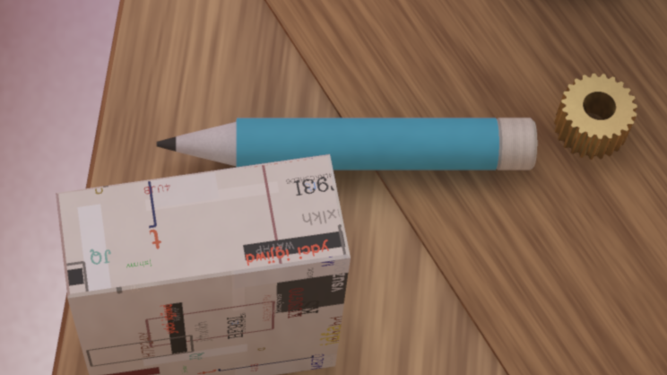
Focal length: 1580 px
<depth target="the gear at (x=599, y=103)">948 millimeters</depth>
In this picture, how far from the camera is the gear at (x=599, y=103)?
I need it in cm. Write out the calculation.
Distance from the camera ≈ 94.8 cm (given)
Answer: 94.8 cm
